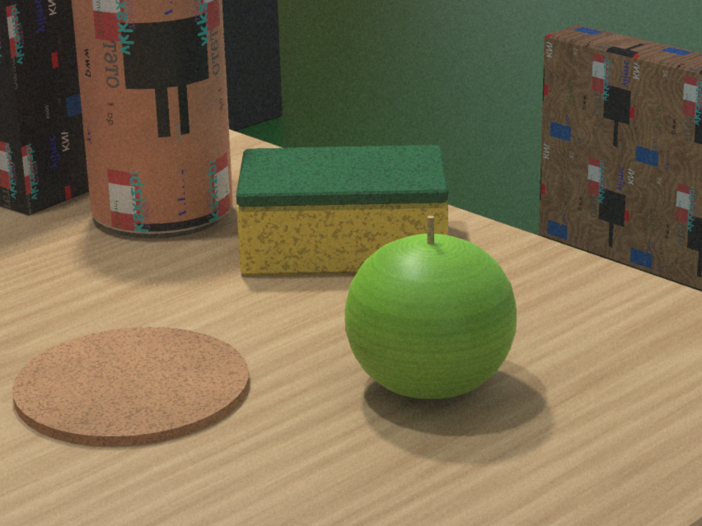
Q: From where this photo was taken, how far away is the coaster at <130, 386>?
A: Roughly 0.598 m
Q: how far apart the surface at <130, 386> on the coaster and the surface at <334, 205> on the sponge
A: Roughly 0.133 m
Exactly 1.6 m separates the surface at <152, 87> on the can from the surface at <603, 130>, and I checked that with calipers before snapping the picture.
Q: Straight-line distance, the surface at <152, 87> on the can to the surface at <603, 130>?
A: 1.6 m
